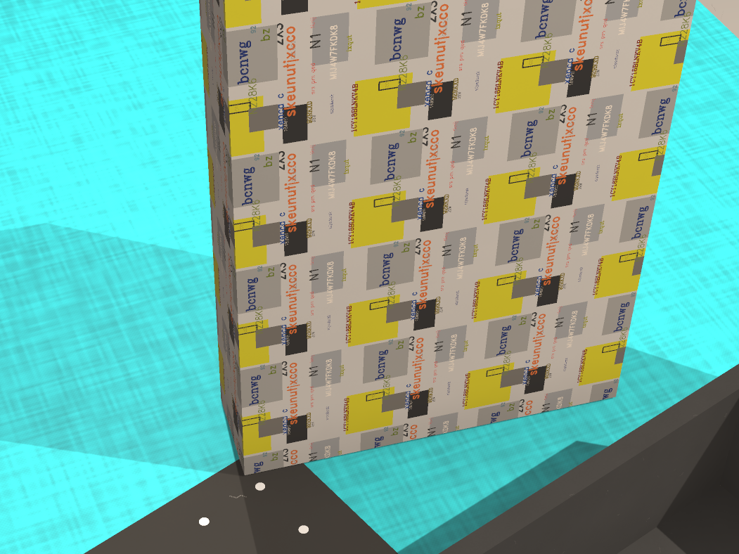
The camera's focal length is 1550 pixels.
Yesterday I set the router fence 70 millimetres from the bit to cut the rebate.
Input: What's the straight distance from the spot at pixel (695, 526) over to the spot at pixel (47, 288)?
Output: 364 millimetres
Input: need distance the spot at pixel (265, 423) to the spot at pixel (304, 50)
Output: 209 millimetres
